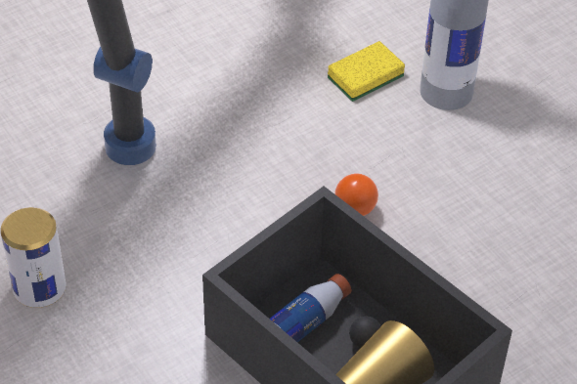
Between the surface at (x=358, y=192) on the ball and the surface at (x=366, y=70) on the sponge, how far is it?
0.8 feet

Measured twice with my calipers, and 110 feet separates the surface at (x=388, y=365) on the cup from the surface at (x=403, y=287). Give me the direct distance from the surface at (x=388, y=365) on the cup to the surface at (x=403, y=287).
110 feet can't be right. It looks like about 0.4 feet.

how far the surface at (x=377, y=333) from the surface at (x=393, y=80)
1.6 feet

